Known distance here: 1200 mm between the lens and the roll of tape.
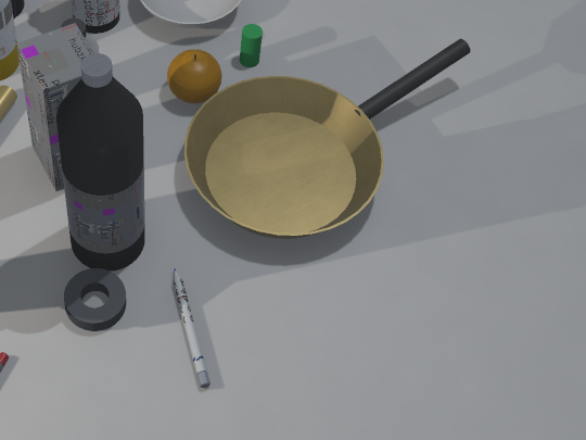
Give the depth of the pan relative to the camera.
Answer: 1360 mm
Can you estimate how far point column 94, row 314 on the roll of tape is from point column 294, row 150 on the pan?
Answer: 343 mm
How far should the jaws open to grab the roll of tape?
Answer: 69 mm
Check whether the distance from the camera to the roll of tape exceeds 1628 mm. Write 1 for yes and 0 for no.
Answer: 0
